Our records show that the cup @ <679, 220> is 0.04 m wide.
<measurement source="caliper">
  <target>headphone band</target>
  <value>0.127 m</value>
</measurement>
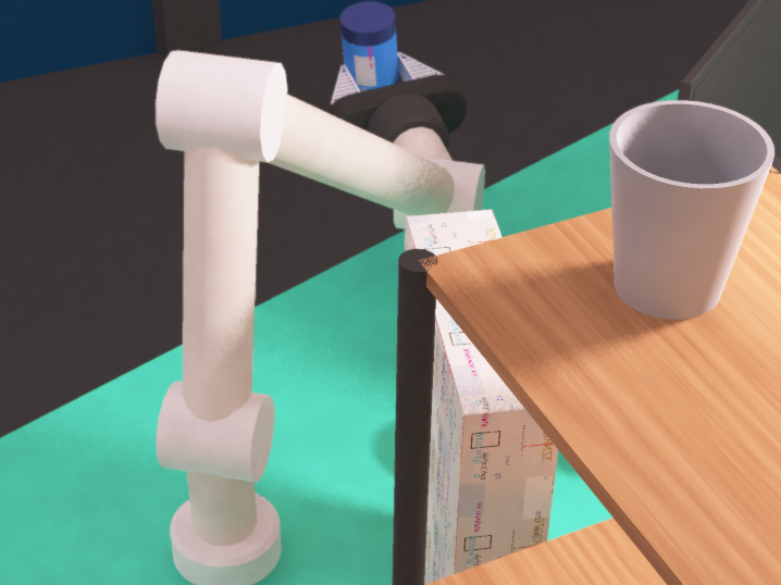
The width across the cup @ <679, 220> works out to 0.04 m.
